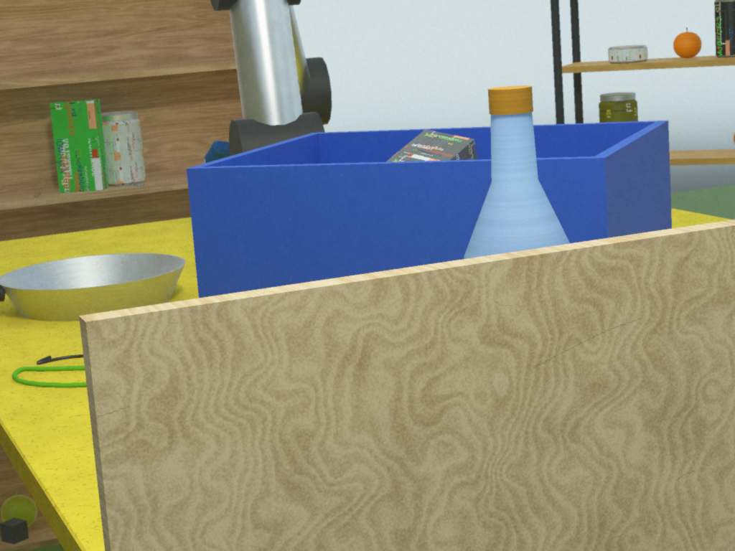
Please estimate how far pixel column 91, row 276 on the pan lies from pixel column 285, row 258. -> 69.6 cm.
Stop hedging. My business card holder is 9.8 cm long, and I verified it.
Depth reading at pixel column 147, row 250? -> 231.5 cm.
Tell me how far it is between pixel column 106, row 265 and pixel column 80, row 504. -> 90.5 cm.
